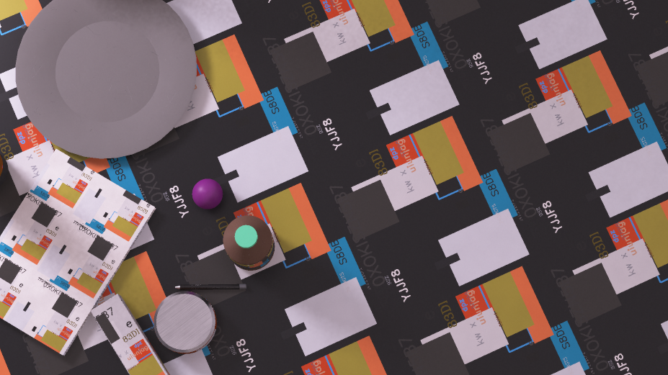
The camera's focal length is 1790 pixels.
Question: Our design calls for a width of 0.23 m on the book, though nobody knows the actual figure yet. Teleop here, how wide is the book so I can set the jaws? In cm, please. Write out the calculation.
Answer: Depth ≈ 249.6 cm
Edge pixels: (10, 221), (109, 282)
Size in the image = √((109 - 10)² + (282 - 221)²) = 116 px
Real size = depth · size in the image / focal length = 249.6 · 116 / 1790 = 16.2 cm
